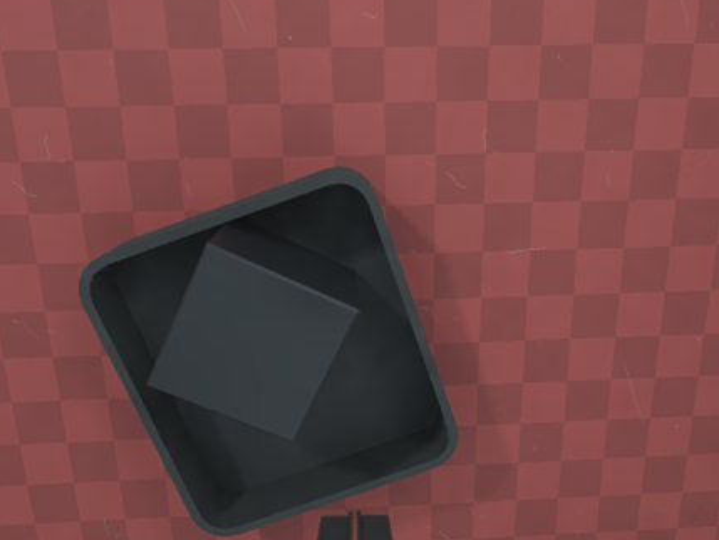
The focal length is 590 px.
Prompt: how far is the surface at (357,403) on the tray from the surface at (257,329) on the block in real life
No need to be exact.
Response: Looks like 9 centimeters.

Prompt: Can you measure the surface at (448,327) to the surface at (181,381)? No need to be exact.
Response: I get 12 centimeters.

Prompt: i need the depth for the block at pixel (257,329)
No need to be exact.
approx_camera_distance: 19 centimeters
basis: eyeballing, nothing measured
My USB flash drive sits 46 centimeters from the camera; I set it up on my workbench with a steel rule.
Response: Maybe 21 centimeters.

